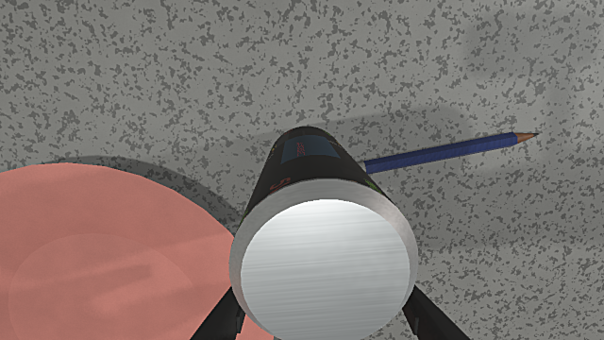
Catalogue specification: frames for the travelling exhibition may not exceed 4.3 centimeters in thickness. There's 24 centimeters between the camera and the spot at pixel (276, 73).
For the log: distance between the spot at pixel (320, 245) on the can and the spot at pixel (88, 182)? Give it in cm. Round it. I get 24 centimeters.
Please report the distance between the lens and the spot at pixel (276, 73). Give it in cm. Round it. It's 24 centimeters, as stated.
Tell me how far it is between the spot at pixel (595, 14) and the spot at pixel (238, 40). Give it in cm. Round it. It comes to 29 centimeters.
